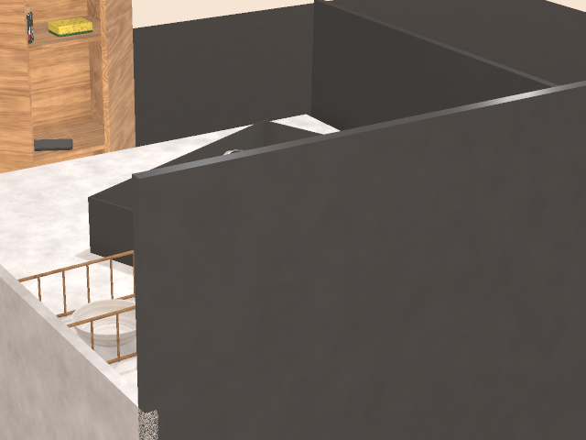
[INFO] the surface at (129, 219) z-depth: 2.55 meters
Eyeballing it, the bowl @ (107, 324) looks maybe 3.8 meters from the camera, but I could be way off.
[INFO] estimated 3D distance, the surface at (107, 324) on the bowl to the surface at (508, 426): 0.73 meters
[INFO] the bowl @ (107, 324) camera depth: 2.34 meters
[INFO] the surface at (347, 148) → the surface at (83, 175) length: 1.28 meters
